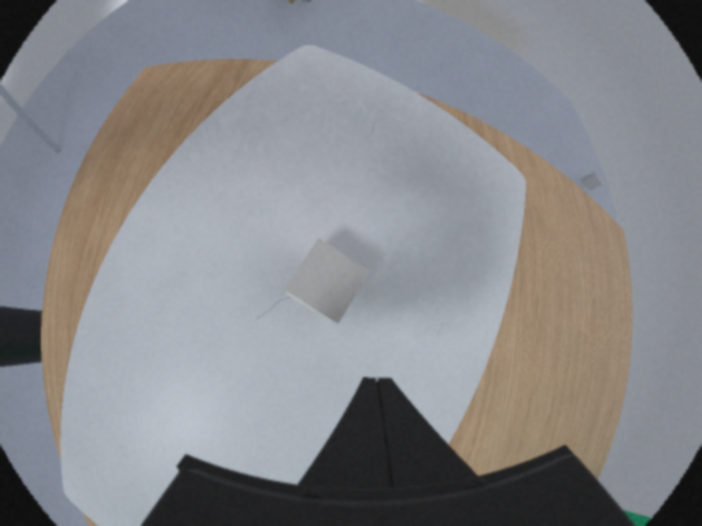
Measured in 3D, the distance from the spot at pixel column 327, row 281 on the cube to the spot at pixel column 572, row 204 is 389 mm.
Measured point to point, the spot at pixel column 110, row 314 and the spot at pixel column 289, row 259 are 144 mm apart.
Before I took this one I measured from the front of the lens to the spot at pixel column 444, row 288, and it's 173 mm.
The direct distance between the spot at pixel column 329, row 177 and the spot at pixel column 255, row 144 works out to 64 mm.
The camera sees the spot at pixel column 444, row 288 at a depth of 173 mm.
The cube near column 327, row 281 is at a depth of 122 mm.
